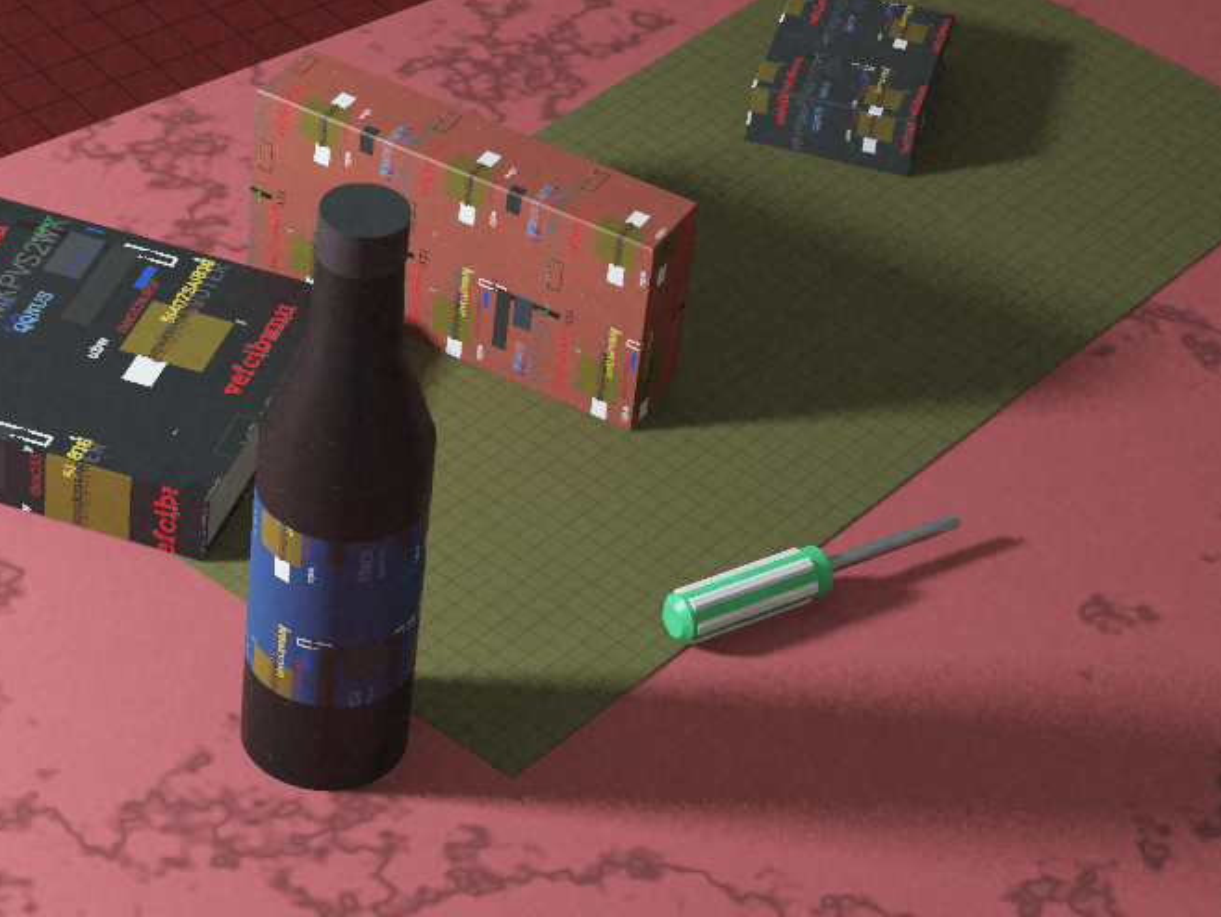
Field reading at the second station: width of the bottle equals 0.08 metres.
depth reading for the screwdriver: 2.09 metres
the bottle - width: 0.08 metres
